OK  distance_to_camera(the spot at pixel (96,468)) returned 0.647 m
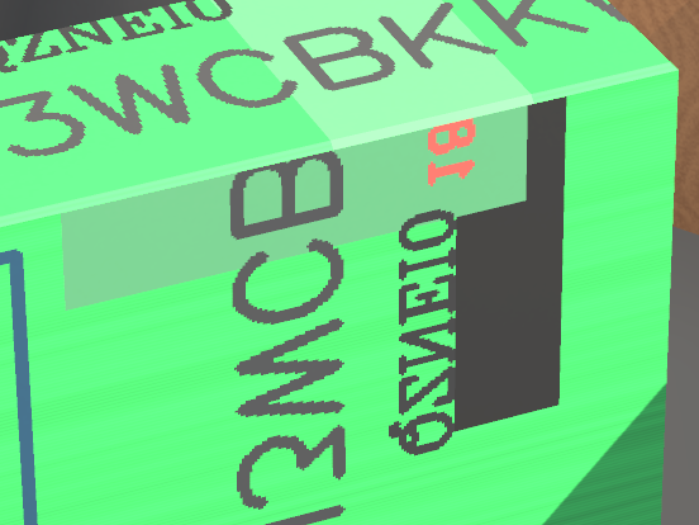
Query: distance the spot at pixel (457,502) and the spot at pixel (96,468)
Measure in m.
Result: 0.065 meters
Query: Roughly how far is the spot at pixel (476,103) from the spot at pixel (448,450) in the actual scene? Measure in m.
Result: 0.061 meters
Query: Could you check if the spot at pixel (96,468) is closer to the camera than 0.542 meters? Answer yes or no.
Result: no
